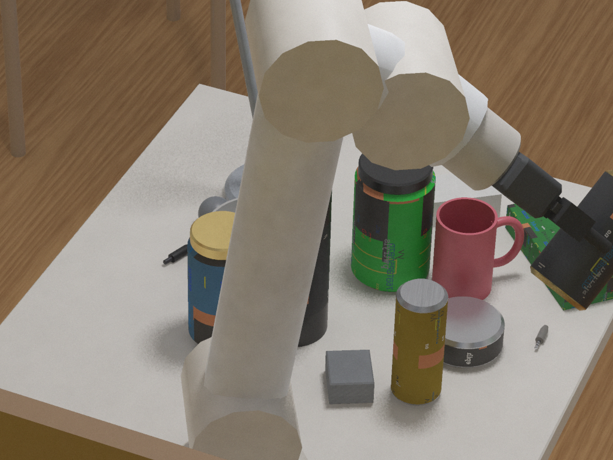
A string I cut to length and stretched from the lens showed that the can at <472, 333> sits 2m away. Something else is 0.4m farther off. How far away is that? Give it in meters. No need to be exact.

2.4m

